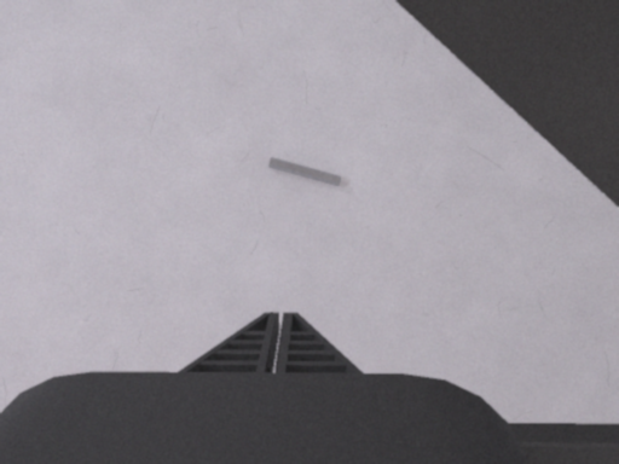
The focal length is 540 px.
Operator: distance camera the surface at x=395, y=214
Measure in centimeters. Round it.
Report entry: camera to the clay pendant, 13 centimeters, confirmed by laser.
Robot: About 44 centimeters from the camera.
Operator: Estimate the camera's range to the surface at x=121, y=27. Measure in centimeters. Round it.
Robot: It's about 44 centimeters away.
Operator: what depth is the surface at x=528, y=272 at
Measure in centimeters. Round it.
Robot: Somewhere near 44 centimeters.
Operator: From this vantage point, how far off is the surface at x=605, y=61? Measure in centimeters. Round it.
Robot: It's roughly 139 centimeters from the lens.
